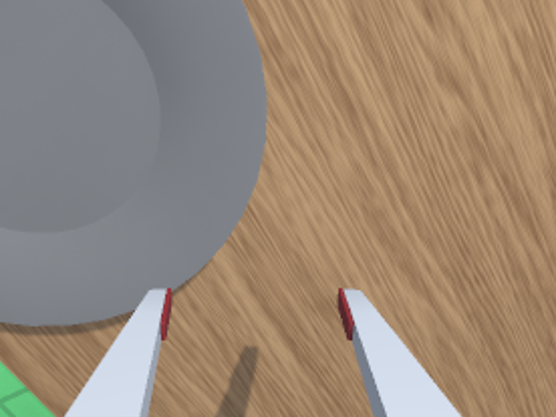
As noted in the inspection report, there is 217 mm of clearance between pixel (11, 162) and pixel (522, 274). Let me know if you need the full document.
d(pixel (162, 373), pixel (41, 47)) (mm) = 153
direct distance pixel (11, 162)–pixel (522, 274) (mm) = 217
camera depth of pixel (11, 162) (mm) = 196
